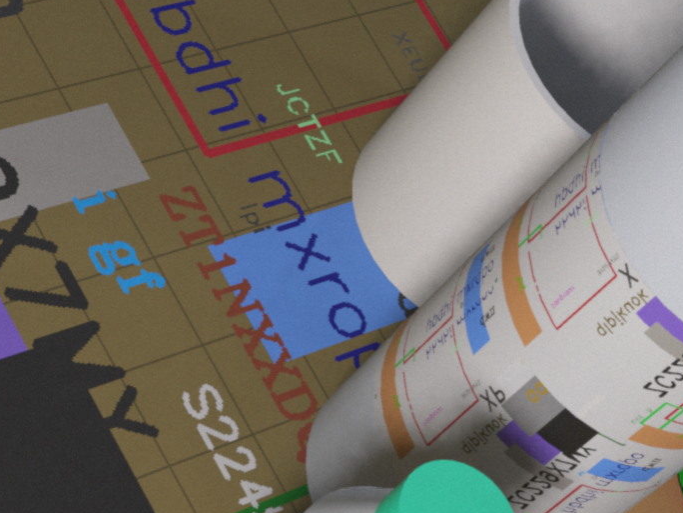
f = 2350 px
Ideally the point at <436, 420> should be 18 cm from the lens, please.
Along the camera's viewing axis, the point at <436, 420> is 59 cm out.
